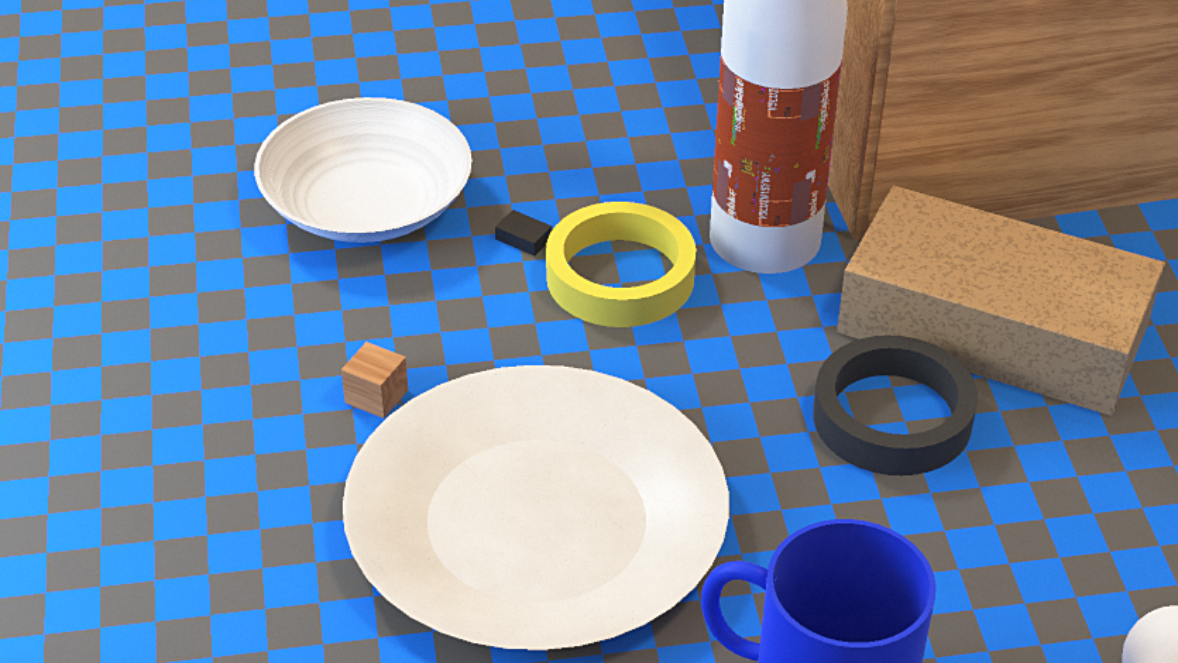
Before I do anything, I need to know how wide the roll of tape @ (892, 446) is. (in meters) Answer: 0.1 m
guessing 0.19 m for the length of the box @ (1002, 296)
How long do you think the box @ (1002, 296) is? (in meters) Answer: 0.18 m
